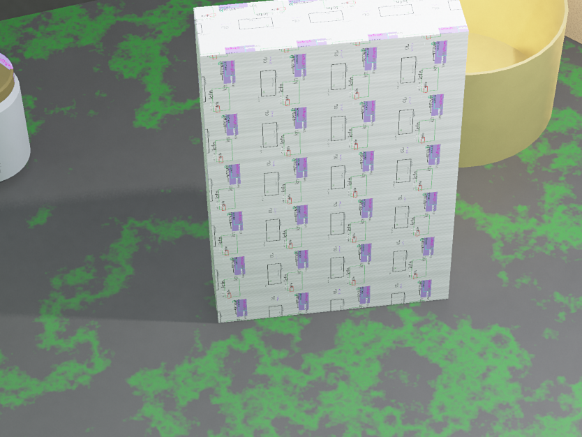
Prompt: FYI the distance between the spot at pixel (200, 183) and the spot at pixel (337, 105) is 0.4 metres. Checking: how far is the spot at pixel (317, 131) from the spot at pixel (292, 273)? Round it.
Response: It comes to 0.2 metres.

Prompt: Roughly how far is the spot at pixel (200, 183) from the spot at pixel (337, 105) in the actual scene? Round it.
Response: It comes to 0.4 metres.

